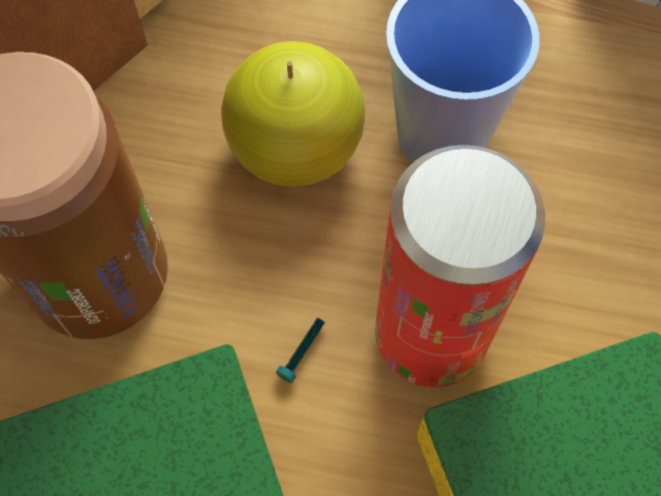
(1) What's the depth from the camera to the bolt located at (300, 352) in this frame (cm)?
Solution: Maybe 42.5 cm.
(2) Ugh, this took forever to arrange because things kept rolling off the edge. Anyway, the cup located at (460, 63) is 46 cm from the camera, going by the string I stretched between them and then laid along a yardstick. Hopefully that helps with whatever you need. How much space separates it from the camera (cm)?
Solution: The stated value is 46 cm.
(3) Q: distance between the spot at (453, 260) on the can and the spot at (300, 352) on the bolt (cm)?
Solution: I get 13.9 cm.
